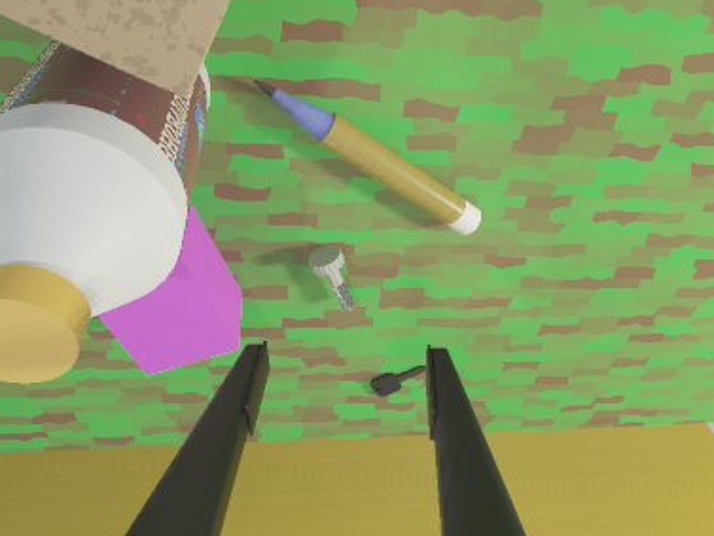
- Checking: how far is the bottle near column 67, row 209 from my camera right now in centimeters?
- About 17 cm.
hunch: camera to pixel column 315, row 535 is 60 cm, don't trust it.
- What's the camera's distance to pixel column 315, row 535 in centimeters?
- About 65 cm.
